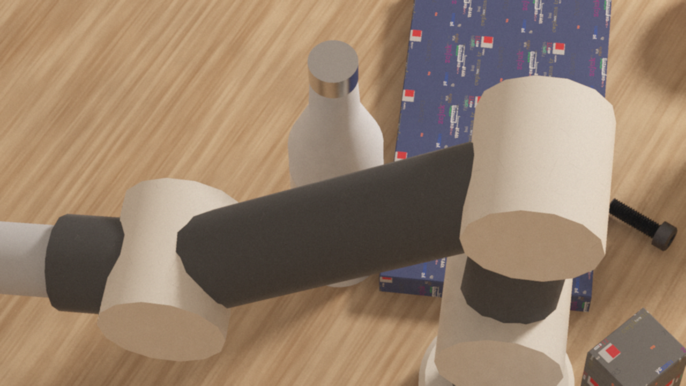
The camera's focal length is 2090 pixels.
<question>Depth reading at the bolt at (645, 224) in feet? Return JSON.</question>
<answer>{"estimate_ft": 4.7}</answer>
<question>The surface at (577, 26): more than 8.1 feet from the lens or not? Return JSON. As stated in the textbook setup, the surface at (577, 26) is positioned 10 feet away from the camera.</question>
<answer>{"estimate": true}</answer>
